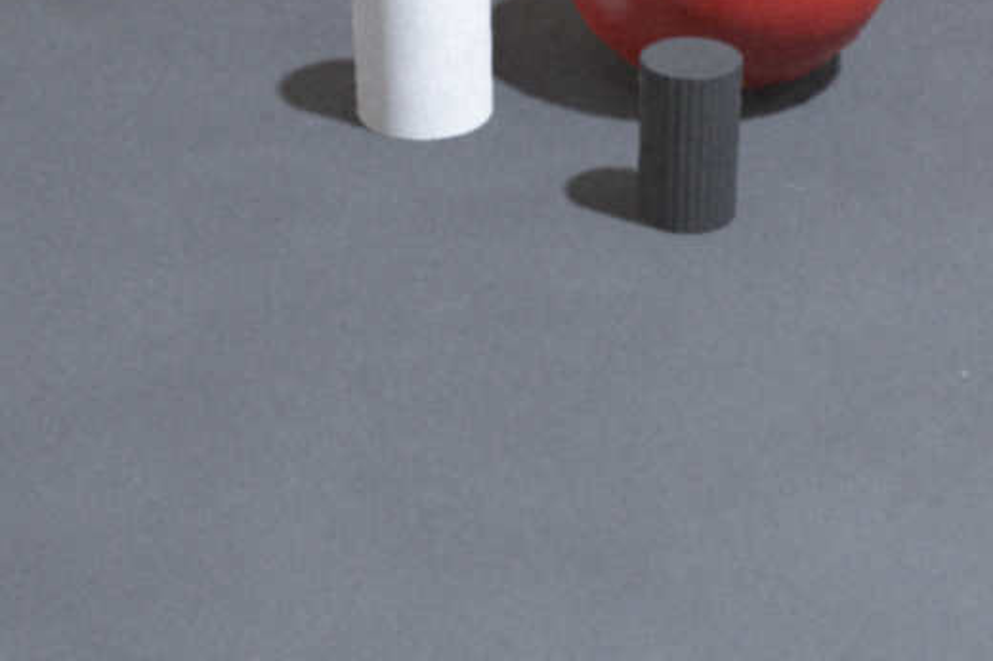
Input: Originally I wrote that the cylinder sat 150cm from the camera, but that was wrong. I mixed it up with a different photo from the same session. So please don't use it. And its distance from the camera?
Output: 37.7cm
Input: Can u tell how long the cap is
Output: 3.4cm
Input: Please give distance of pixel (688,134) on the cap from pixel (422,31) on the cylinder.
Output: 6.1cm
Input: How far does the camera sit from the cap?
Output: 34.6cm
